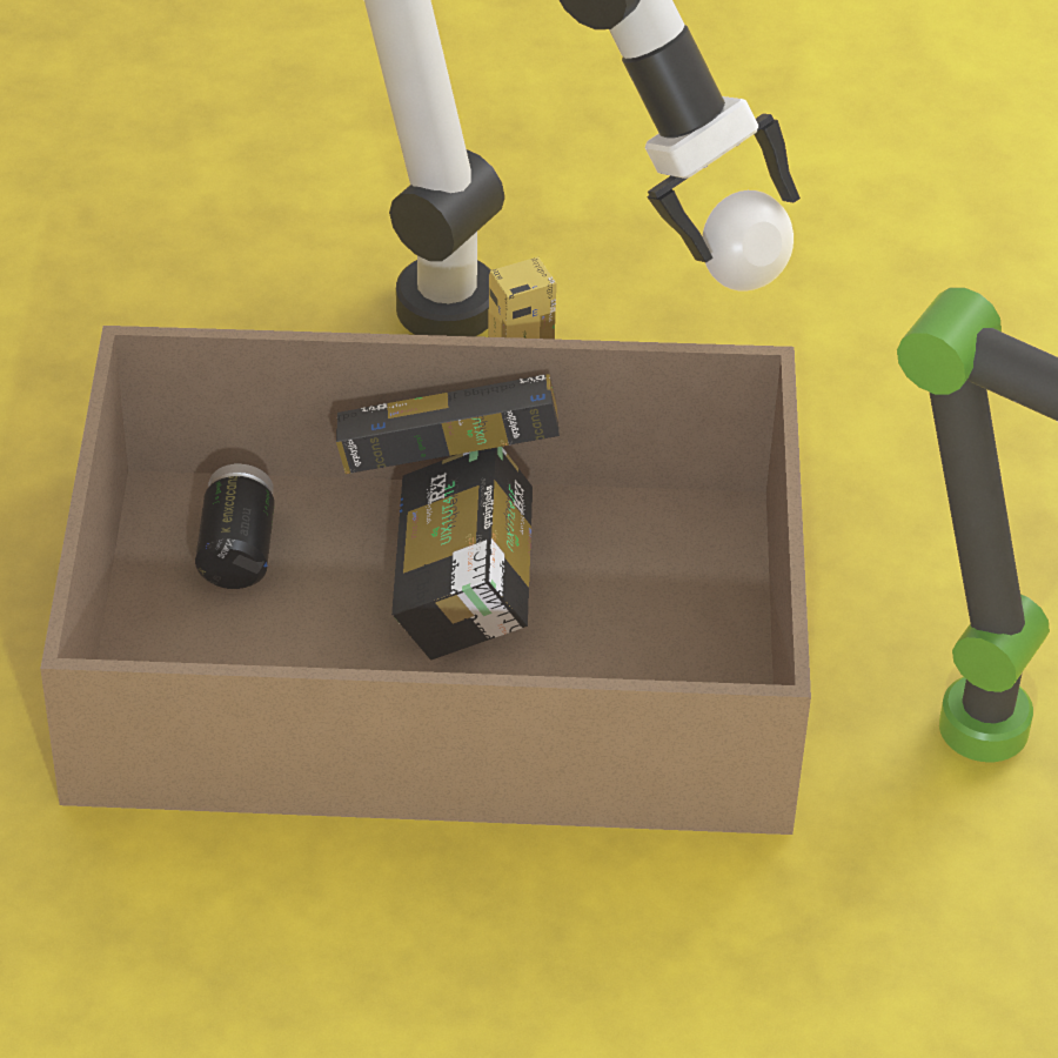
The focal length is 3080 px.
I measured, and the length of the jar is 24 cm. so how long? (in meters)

Using the given value, 0.24 m.

